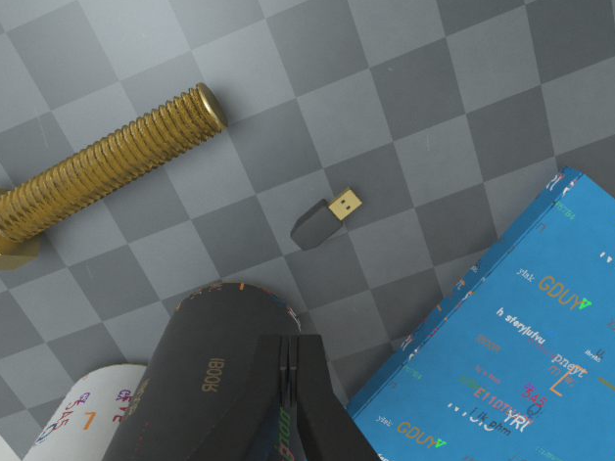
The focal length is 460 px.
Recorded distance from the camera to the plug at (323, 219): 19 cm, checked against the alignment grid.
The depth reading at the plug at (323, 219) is 19 cm.
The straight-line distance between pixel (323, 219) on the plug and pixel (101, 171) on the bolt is 8.7 cm.
